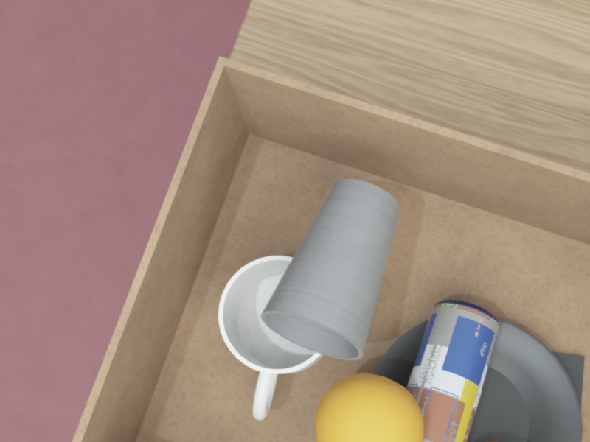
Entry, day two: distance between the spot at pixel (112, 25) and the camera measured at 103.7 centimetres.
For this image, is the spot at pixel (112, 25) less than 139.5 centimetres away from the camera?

yep

